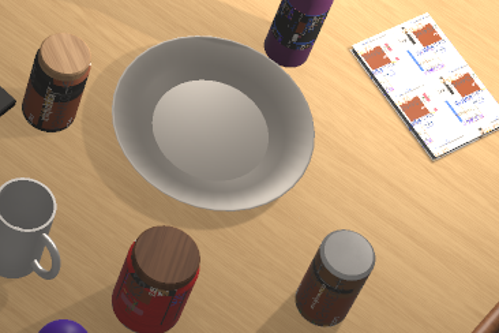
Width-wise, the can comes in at 0.06 metres.
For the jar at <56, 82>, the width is 0.06 metres.
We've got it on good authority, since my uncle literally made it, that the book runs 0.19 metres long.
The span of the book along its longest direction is 0.19 metres.
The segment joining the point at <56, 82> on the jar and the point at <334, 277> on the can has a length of 0.4 metres.
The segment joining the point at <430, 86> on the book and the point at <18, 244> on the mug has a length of 0.64 metres.
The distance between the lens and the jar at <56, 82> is 2.56 metres.
